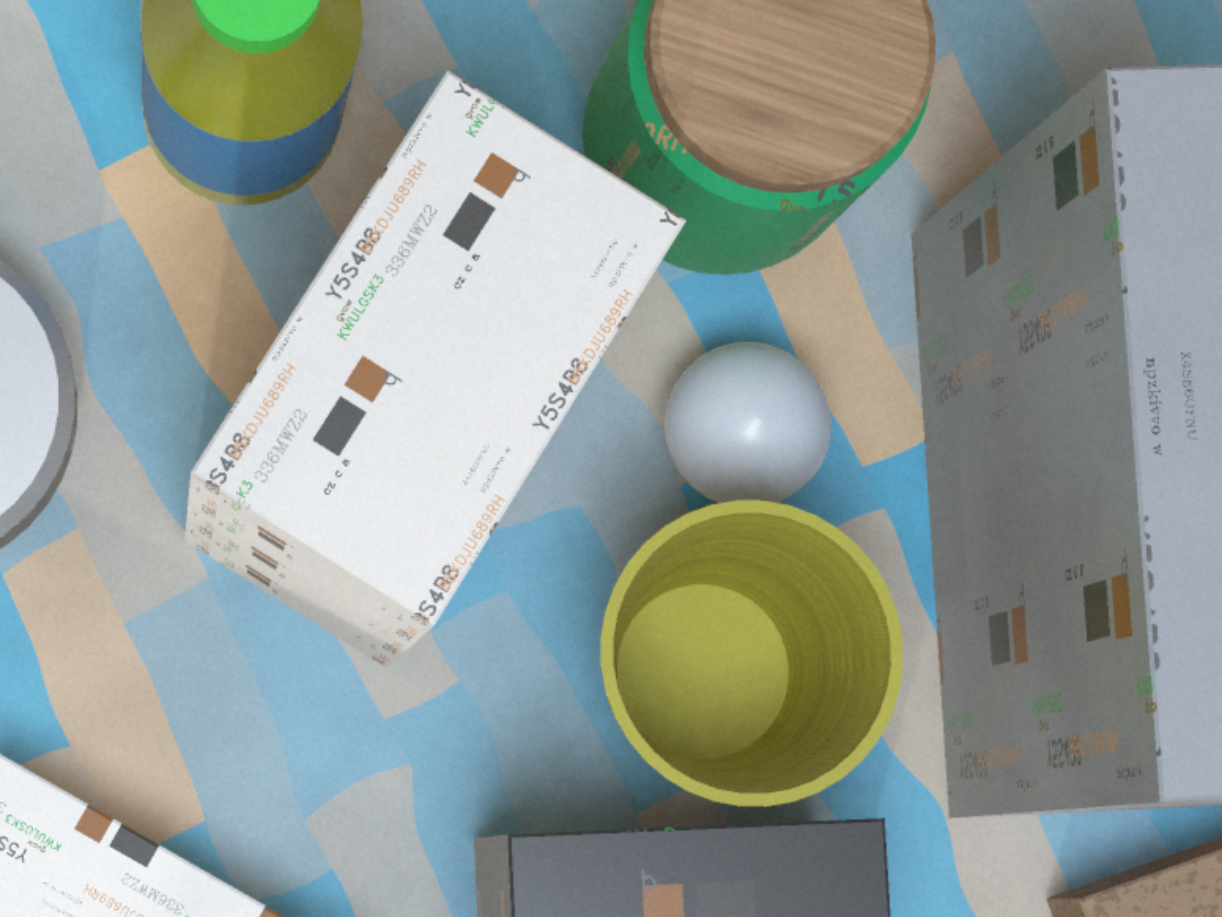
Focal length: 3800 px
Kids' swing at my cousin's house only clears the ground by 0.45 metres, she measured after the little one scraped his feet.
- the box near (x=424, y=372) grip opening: 0.062 metres
